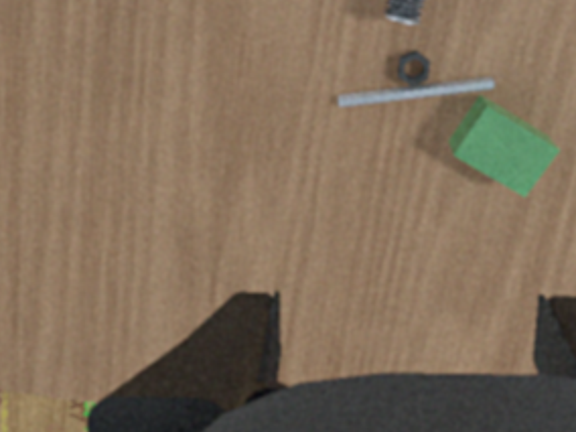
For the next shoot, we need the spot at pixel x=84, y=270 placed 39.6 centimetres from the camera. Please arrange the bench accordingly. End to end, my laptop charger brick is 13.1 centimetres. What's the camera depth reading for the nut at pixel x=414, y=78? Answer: 40.9 centimetres
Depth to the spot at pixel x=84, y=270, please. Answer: 47.6 centimetres
